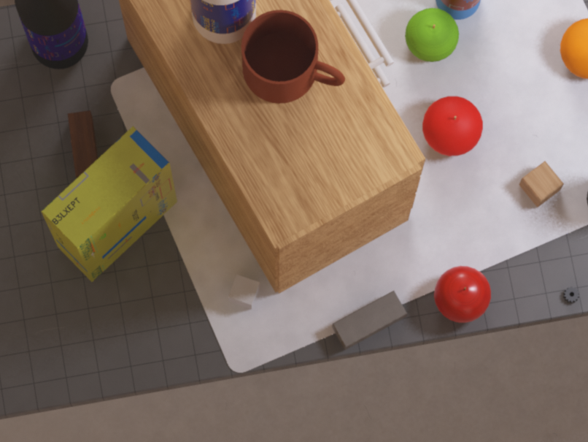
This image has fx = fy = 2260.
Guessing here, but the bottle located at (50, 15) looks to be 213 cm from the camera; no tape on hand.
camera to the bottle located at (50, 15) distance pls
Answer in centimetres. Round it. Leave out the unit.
277
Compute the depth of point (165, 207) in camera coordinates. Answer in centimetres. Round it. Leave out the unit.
290
